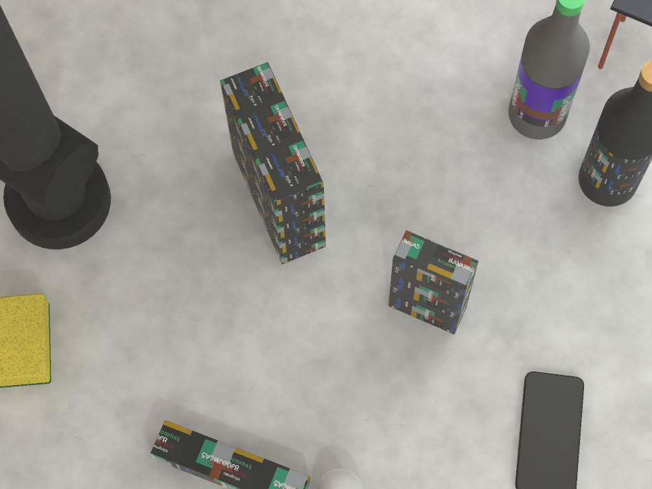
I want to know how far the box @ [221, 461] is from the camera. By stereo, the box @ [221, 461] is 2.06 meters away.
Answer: 2.06 meters
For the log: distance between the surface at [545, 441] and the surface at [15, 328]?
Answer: 0.78 meters
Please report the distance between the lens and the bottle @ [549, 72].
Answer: 2.06 meters
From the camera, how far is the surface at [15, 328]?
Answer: 2.13 meters
